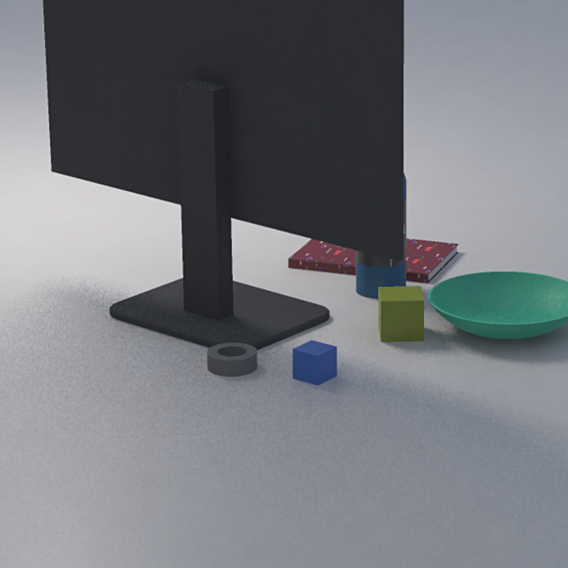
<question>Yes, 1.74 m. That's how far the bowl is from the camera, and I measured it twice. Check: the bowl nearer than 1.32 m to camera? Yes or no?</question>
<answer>No.</answer>
